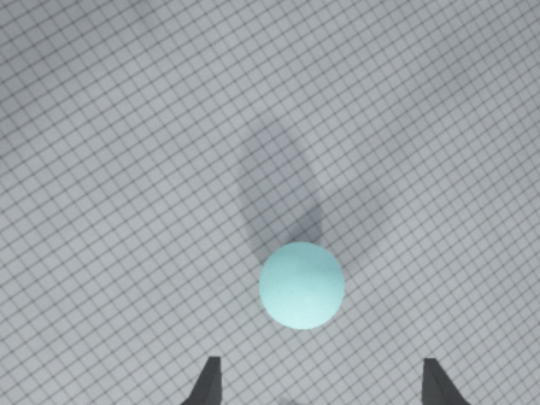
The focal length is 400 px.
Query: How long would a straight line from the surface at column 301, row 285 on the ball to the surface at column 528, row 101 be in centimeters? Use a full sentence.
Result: Measured in 3D, the distance from the surface at column 301, row 285 on the ball to the surface at column 528, row 101 is 24.4 centimeters.
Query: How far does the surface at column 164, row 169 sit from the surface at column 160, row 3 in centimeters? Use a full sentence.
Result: A straight line from the surface at column 160, row 3 to the surface at column 164, row 169 would be 11.4 centimeters long.
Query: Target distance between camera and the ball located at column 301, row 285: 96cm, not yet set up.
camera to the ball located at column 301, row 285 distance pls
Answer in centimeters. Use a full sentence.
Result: The range from the camera to the ball located at column 301, row 285 is 23.8 centimeters.
